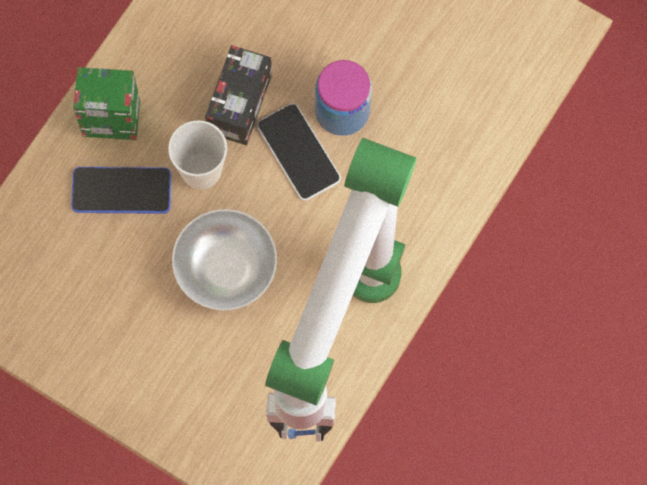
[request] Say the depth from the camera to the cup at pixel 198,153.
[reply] Roughly 10.2 ft
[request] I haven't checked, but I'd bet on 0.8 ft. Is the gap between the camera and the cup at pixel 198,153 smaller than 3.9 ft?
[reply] No
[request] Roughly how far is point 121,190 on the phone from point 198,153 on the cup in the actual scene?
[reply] Roughly 0.4 ft
